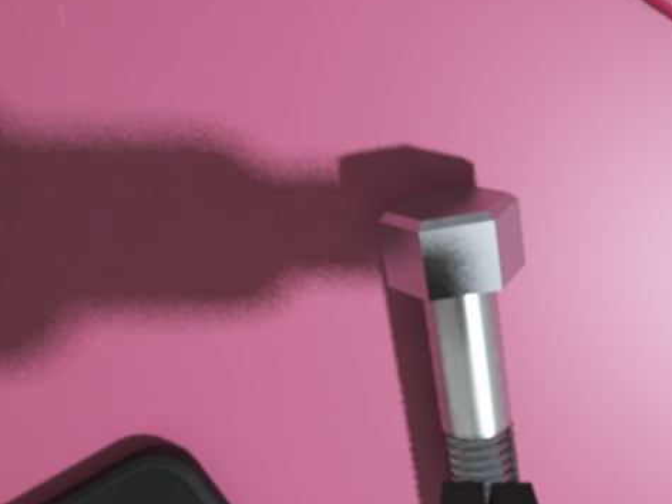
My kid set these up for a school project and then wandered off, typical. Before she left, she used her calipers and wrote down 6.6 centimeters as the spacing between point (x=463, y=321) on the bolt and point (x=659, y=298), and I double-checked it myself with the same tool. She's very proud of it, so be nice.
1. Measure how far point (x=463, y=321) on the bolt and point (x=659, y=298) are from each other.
6.6 centimeters.
